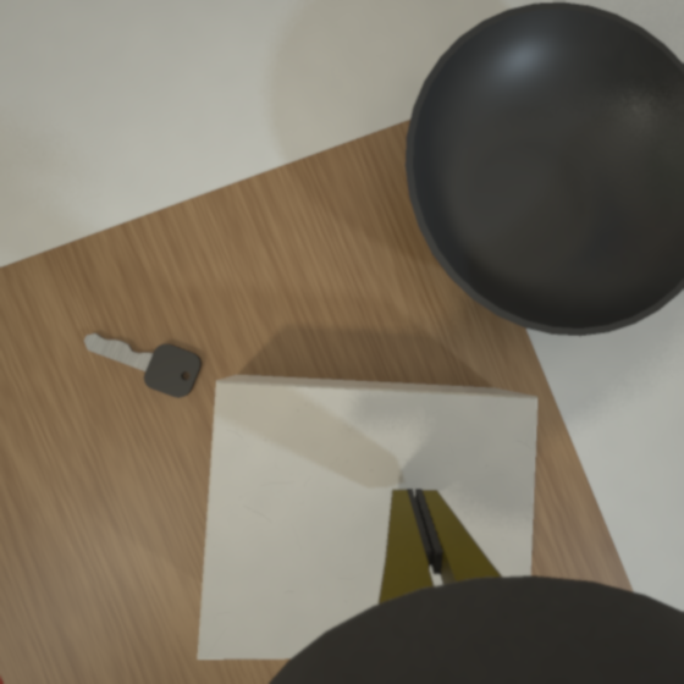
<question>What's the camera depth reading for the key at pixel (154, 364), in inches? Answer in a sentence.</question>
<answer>That's 5.9 inches.</answer>
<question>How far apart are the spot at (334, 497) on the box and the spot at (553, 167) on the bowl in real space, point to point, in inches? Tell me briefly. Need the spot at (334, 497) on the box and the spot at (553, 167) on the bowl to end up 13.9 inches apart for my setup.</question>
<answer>Around 7.2 inches, point to point.</answer>
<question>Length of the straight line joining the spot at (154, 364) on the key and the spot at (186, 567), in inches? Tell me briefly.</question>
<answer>3.6 inches or so.</answer>
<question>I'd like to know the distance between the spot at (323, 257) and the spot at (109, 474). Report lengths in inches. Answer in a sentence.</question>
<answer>It's about 5.4 inches.</answer>
